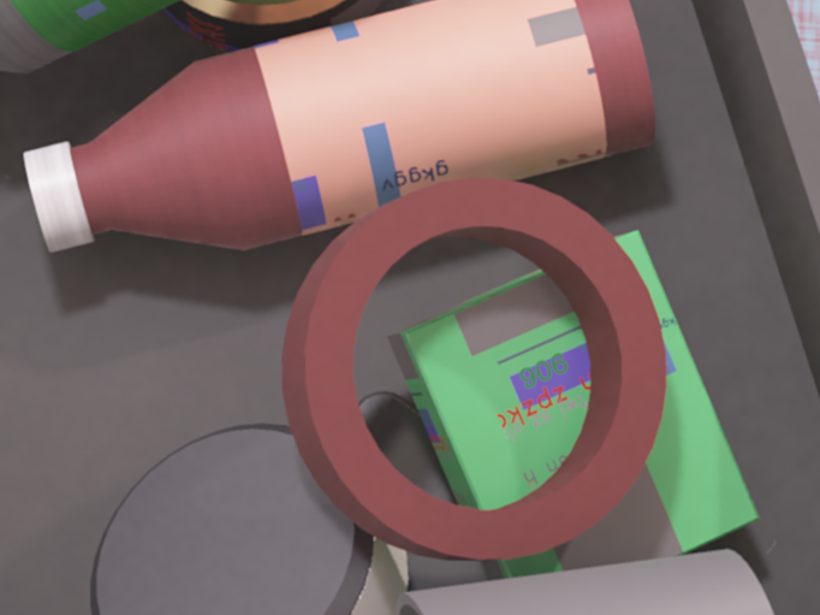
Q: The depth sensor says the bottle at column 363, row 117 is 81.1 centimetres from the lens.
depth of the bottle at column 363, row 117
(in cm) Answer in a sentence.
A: The scene depth at the bottle at column 363, row 117 is 81.1 centimetres.
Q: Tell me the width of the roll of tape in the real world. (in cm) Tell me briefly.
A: In reality, the roll of tape is 10.5 centimetres wide.
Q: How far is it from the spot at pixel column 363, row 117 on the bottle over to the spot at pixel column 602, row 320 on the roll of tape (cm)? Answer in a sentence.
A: Between the spot at pixel column 363, row 117 on the bottle and the spot at pixel column 602, row 320 on the roll of tape, the distance is 9.3 centimetres.
